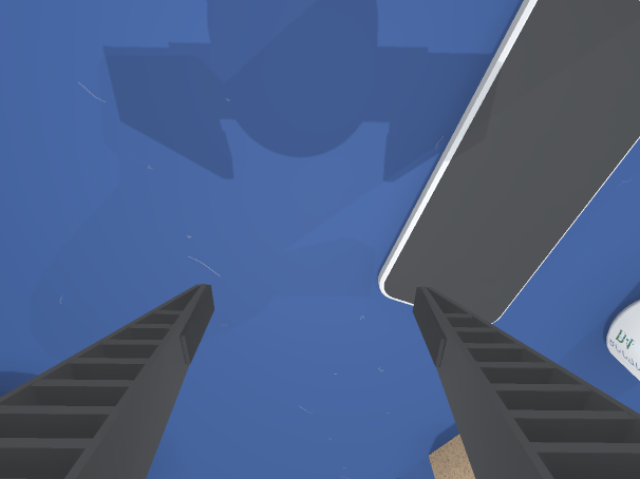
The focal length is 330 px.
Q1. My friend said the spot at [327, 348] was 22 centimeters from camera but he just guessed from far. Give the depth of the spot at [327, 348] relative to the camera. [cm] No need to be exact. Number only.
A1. 21

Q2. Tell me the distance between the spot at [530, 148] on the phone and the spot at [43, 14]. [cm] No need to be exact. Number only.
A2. 21

